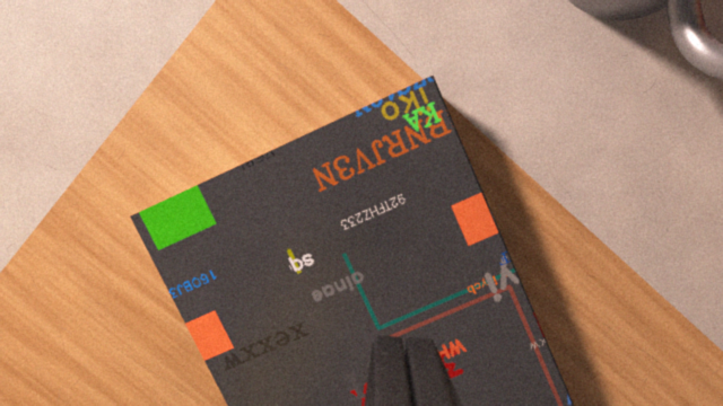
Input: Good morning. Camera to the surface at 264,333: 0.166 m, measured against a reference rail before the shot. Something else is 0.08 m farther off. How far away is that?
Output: 0.246 m
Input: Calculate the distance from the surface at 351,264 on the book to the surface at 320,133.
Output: approximately 0.053 m
